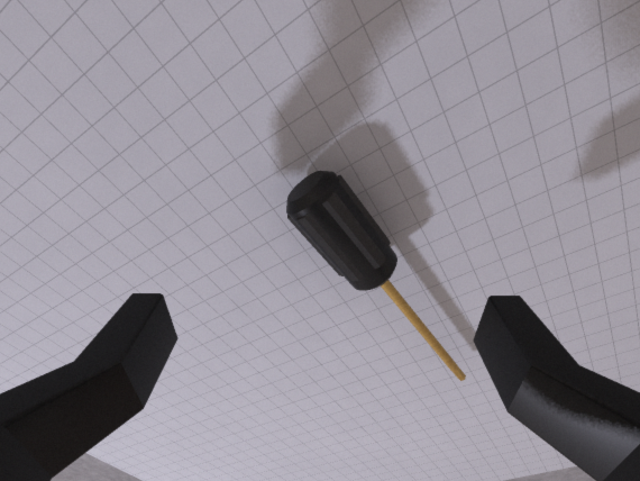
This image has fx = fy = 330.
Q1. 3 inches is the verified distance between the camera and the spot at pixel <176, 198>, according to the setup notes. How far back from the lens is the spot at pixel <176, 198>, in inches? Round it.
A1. 3 inches

